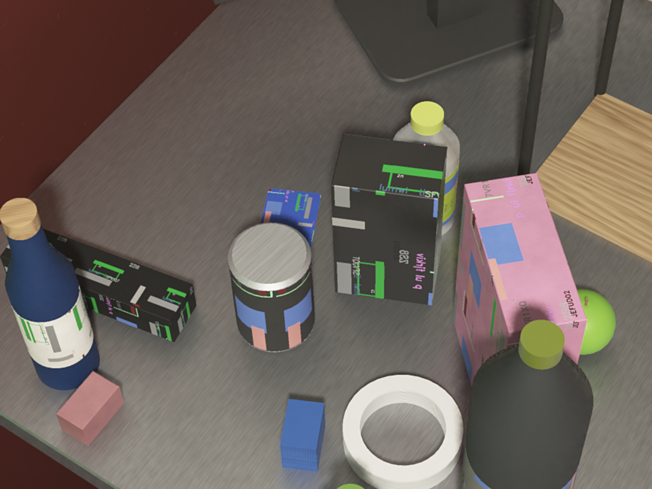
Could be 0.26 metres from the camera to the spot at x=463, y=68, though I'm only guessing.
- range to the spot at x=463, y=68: 1.533 metres
